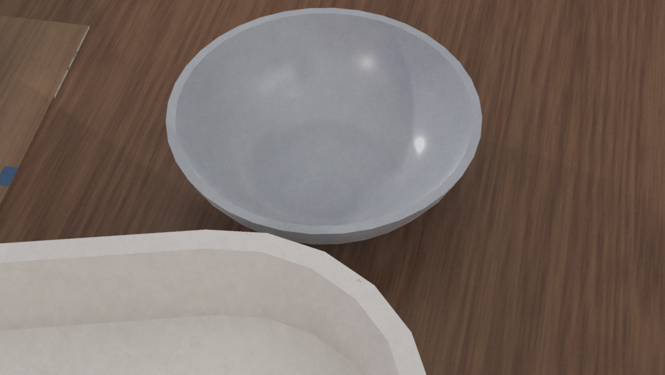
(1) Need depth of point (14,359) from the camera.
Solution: 29.7cm
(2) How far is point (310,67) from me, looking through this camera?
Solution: 36.4cm
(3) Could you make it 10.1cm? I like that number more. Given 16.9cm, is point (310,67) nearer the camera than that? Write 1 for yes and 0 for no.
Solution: 0
